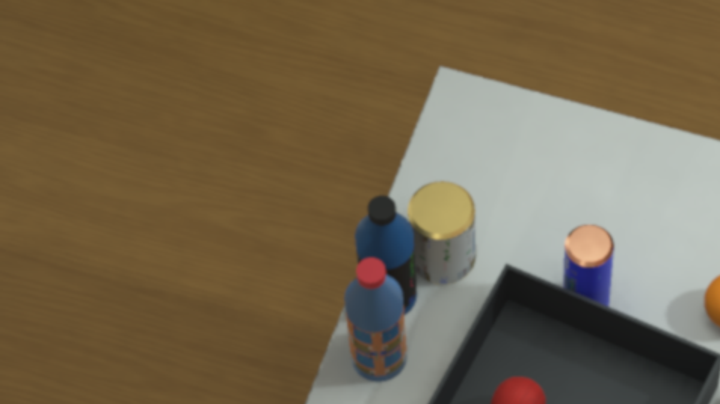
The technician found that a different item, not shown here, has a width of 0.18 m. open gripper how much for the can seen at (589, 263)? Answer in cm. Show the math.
Depth ≈ 260.0 cm
Edges: (565, 262), (611, 266)
Size in pixels = sqrt((611 - 565)^2 + (266 - 262)^2) = 46 px
Focal length ≈ 2420 px
True size = depth * size in pixels / focal length = 260.0 * 46 / 2420 = 4.9 cm
